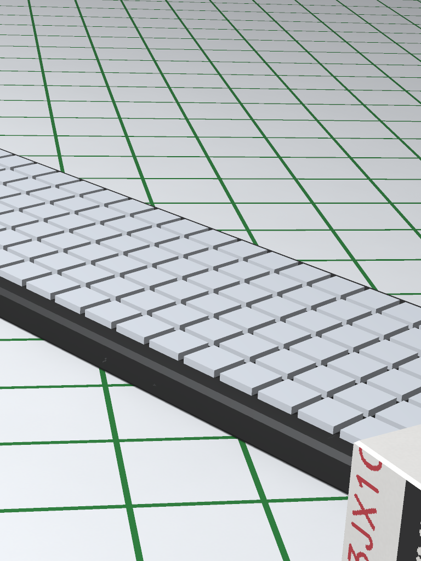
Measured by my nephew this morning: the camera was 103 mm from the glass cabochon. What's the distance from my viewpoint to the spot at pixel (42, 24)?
It's roughly 1174 mm from the lens.
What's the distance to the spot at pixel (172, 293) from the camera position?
The depth is 564 mm.
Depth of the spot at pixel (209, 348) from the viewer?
The camera is 514 mm from the spot at pixel (209, 348).
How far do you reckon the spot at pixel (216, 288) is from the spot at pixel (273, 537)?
That's roughly 168 mm.
